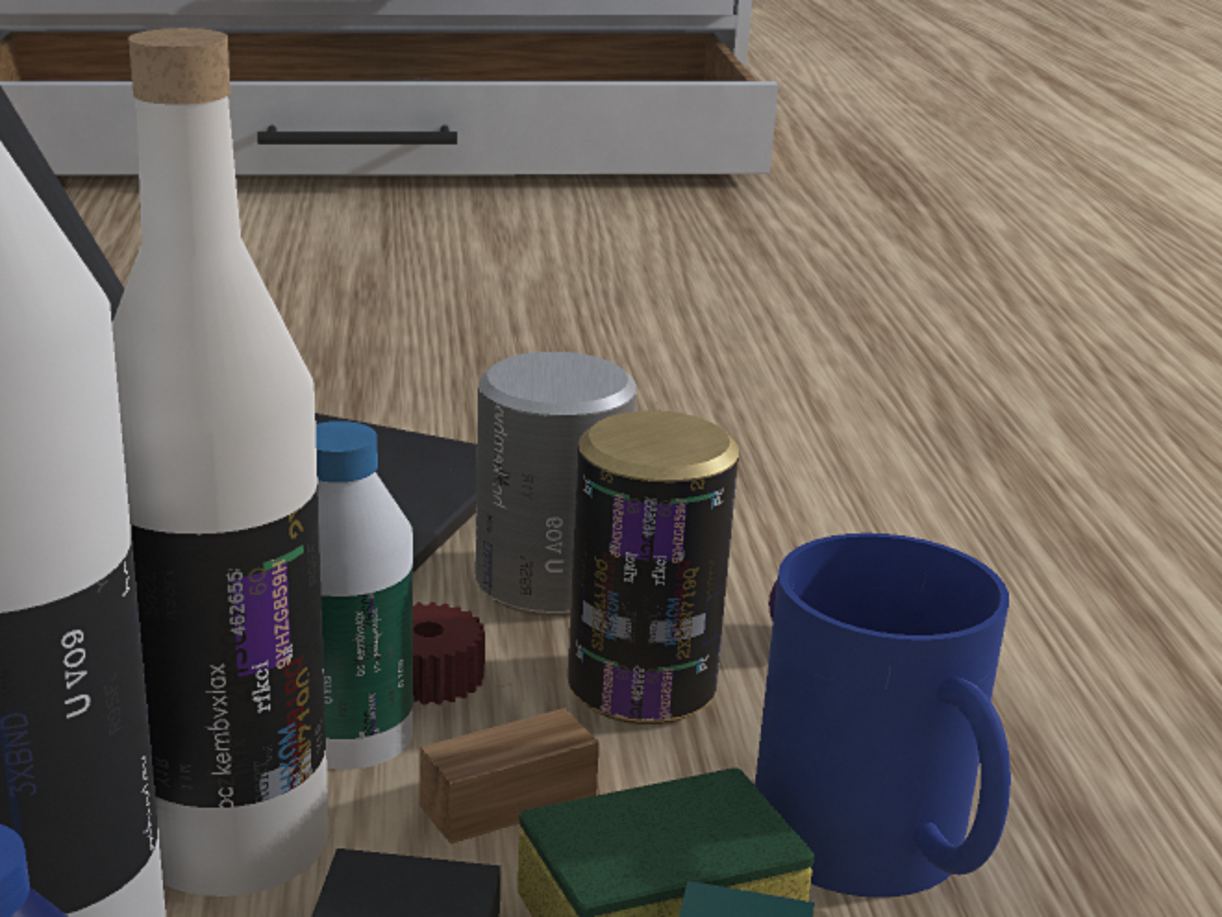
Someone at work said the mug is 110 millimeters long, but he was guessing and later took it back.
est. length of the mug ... 136 millimeters
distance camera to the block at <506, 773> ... 652 millimeters
